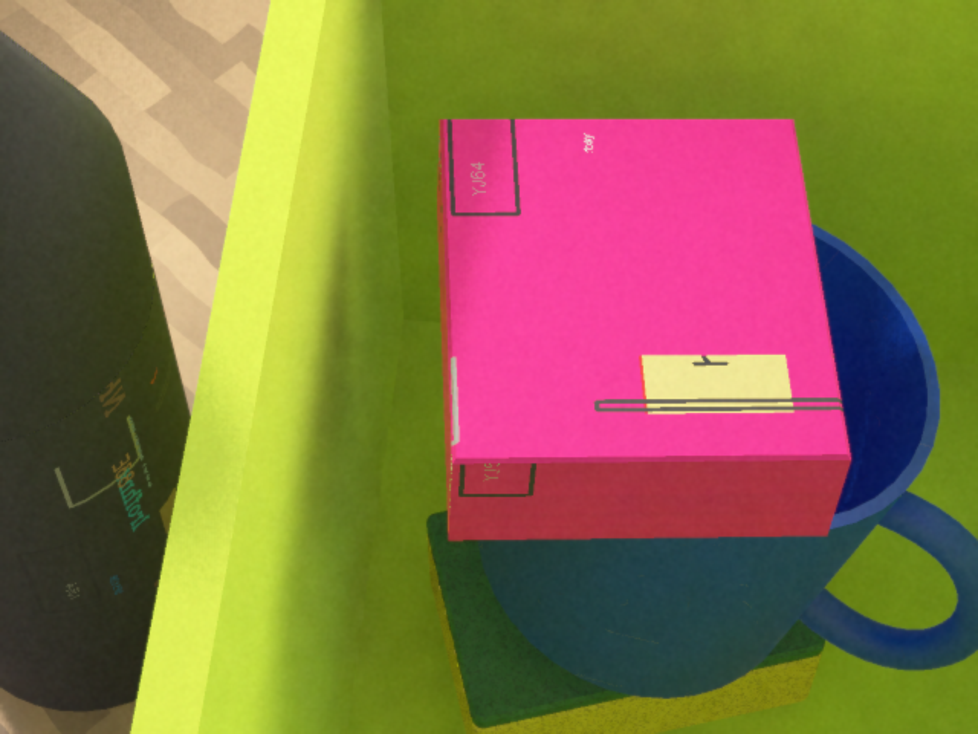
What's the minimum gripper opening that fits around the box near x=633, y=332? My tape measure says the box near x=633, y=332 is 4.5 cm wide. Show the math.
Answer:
True span ~ 4.5 cm, as given
There's nothing to calculate: the width is 4.5 cm.
